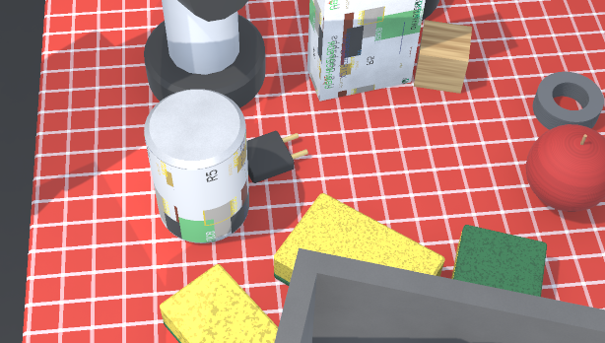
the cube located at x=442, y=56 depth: 80 centimetres
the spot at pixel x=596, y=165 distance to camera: 72 centimetres
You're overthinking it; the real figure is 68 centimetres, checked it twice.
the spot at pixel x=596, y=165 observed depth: 68 centimetres
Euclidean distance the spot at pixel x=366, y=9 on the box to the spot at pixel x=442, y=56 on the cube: 9 centimetres
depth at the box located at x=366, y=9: 71 centimetres
